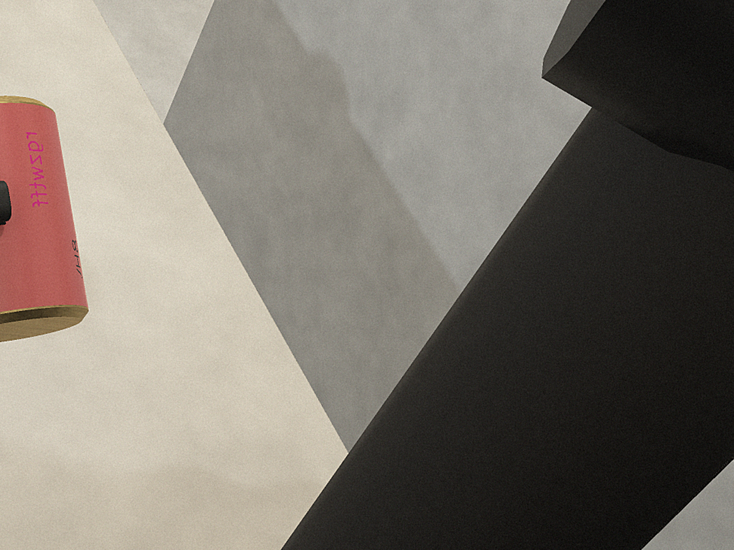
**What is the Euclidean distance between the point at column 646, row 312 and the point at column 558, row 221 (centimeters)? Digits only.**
3.1

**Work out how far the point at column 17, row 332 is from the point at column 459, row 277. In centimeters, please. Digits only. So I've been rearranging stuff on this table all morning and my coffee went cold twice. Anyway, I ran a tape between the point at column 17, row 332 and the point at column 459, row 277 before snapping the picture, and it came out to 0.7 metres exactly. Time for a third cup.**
70

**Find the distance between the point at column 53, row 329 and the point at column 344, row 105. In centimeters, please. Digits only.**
77.2

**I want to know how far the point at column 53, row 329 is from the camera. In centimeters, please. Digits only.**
71.5

